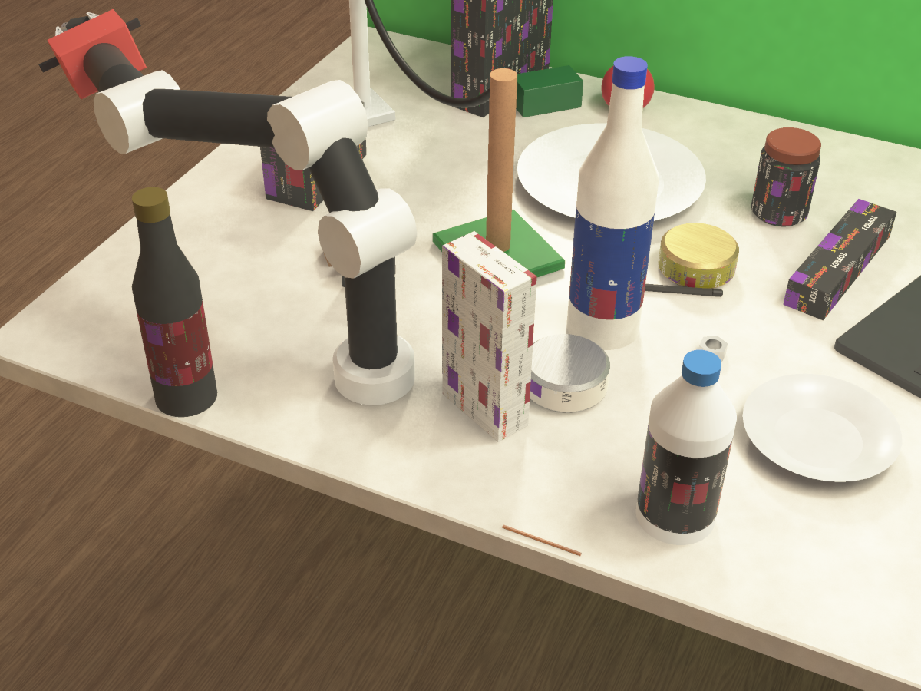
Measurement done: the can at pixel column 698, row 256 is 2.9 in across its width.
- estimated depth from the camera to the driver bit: 37 in
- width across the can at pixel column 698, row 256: 2.9 in
